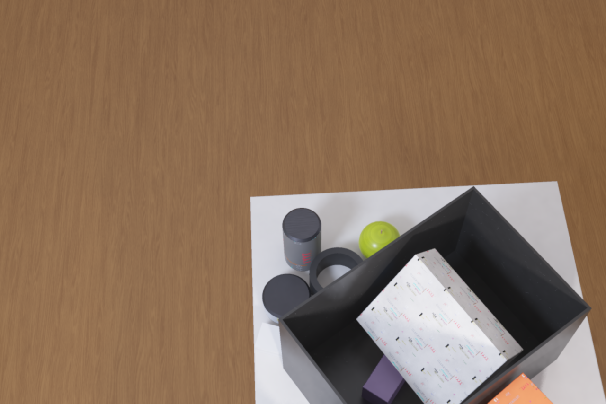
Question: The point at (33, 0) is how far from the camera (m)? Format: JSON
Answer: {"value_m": 2.86}

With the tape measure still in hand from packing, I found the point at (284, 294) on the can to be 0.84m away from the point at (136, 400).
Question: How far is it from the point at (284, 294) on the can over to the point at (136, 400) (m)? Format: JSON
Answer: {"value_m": 0.84}

